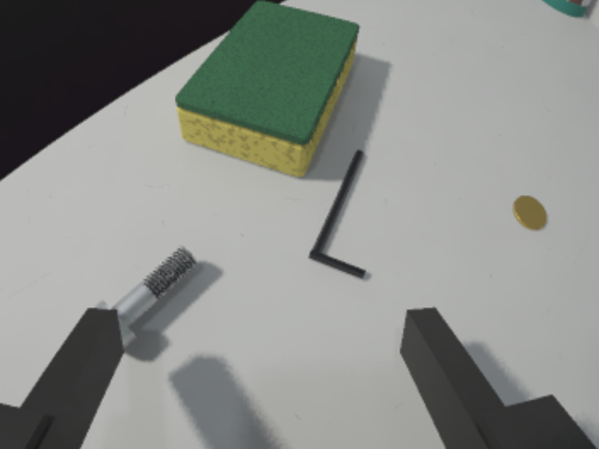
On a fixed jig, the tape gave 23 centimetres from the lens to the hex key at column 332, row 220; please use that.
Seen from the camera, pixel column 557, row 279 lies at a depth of 22.5 centimetres.
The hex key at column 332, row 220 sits 23 centimetres from the camera.
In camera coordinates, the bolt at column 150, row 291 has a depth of 18.7 centimetres.
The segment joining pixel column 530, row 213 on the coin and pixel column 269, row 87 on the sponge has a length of 17.9 centimetres.
